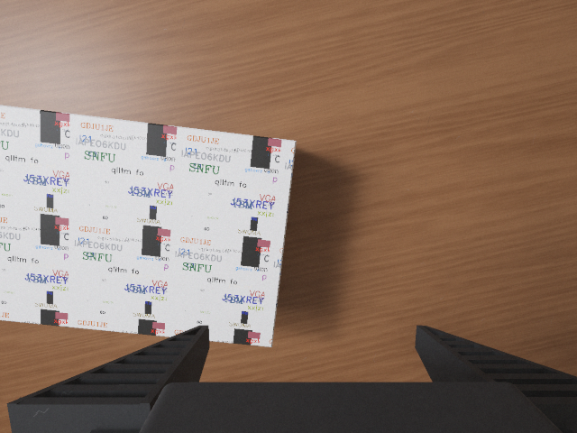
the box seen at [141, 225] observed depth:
0.192 m
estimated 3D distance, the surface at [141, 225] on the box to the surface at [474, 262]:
0.252 m
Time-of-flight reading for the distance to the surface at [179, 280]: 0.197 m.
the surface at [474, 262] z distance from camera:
0.26 m
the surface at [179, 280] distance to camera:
0.197 m
